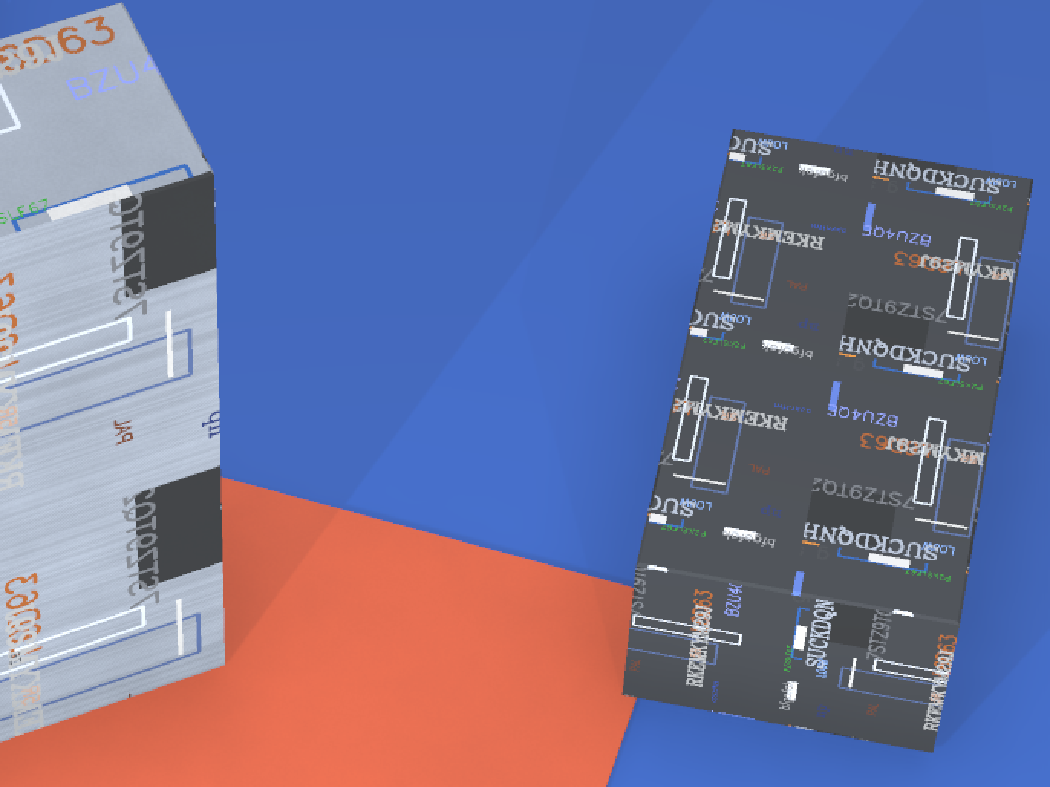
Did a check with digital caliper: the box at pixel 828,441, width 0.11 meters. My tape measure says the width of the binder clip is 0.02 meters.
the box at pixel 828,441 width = 0.11 meters.
